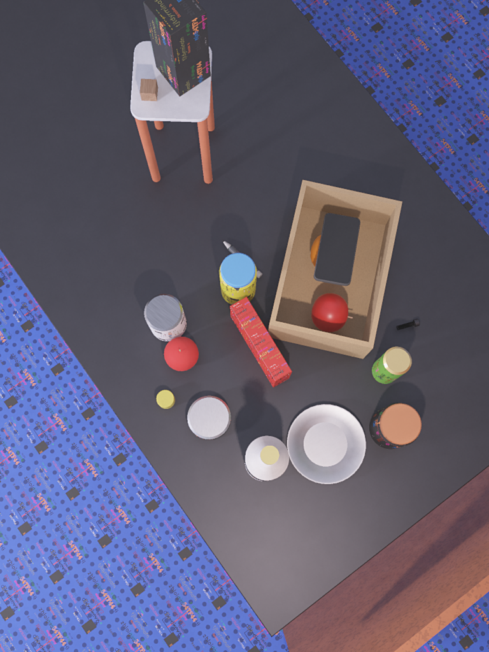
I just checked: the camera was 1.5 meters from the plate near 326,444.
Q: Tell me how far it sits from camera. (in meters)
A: 1.5
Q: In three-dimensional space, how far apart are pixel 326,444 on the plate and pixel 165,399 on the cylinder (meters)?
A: 0.3
